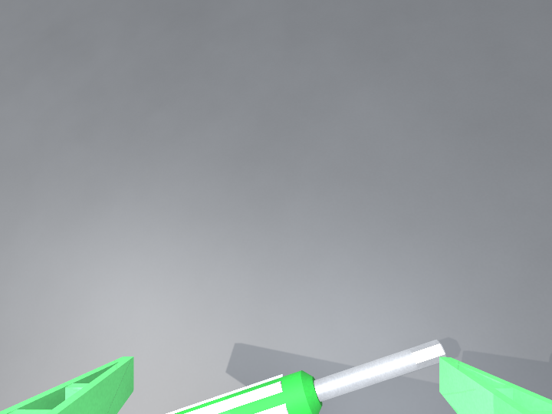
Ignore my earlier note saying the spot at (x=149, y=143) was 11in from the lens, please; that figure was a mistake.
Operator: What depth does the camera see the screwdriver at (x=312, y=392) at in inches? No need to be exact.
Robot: 5
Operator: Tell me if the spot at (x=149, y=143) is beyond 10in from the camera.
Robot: No
